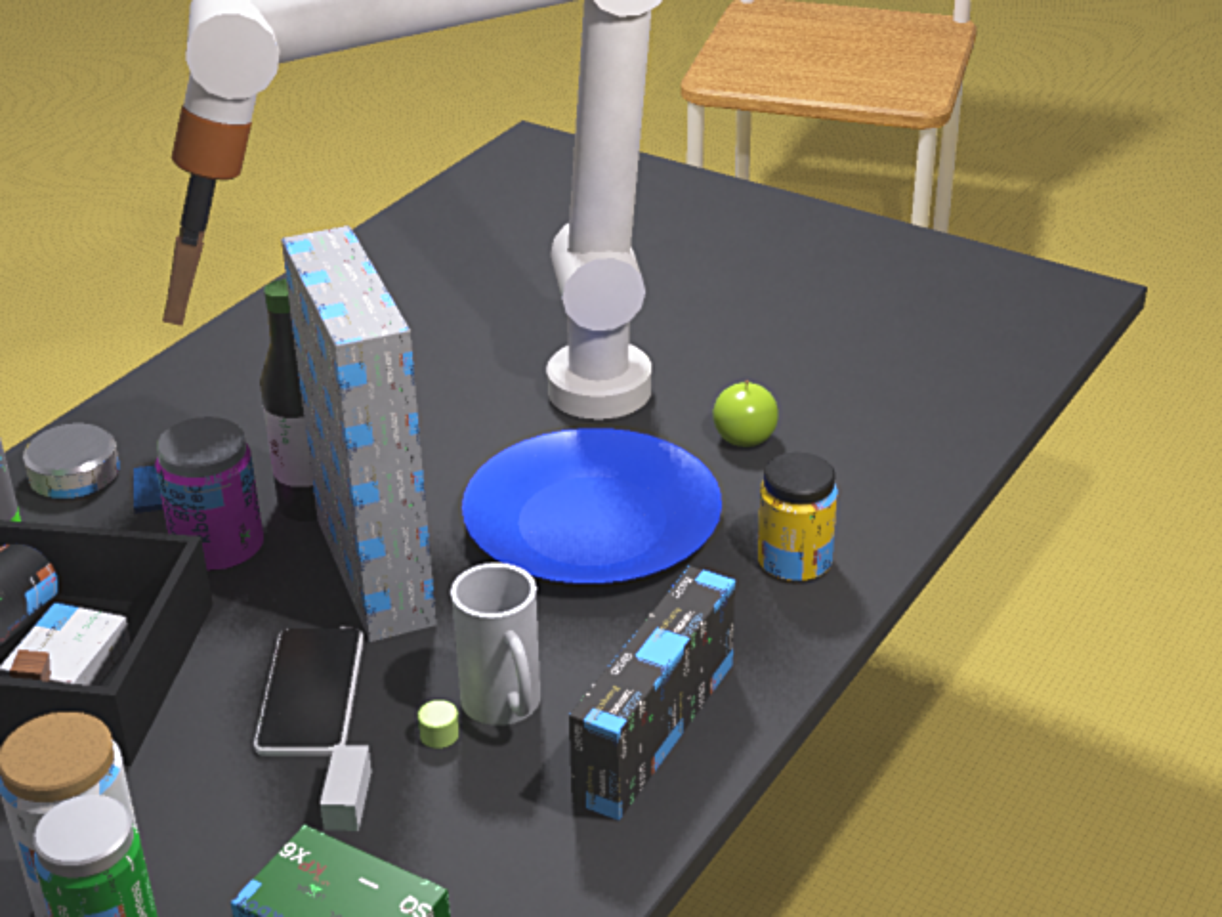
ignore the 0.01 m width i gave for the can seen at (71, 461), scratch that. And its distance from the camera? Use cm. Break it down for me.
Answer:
Physical size ≈ 8.1 cm
Edge pixels: (28, 471), (116, 451)
Size in pixels = √((116 − 28)² + (471 − 451)²) = 90 px
Focal length ≈ 1850 px
Distance from the camera = focal length × physical size ÷ size in pixels = 1850 × 8.1 ÷ 90 = 166.5 cm
